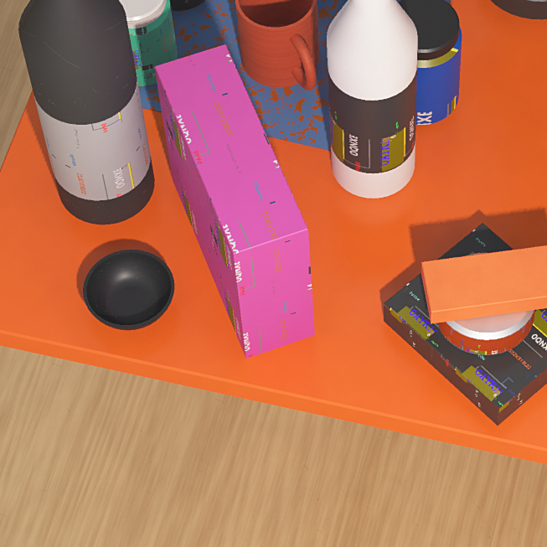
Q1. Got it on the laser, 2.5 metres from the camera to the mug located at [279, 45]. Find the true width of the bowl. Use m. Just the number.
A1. 0.1

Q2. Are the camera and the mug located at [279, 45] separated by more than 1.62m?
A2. yes

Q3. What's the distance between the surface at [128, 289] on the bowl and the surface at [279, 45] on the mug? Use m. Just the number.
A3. 0.35

